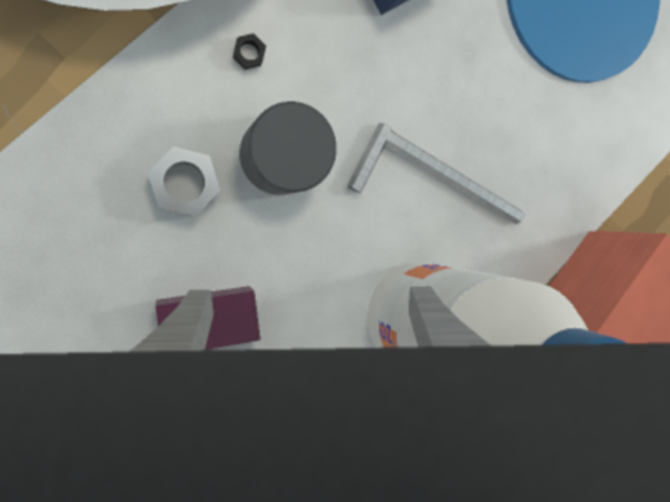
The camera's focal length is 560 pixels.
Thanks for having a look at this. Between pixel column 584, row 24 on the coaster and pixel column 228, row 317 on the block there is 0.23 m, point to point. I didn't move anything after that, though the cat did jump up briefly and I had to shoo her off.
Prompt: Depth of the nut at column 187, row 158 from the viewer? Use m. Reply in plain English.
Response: The nut at column 187, row 158 is at a depth of 0.228 m.

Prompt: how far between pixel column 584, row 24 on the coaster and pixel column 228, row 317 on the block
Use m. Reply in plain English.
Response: Measured in 3D, the distance from pixel column 584, row 24 on the coaster to pixel column 228, row 317 on the block is 0.23 m.

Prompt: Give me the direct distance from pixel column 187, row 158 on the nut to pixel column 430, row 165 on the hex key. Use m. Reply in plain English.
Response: Straight-line distance, pixel column 187, row 158 on the nut to pixel column 430, row 165 on the hex key: 0.112 m.

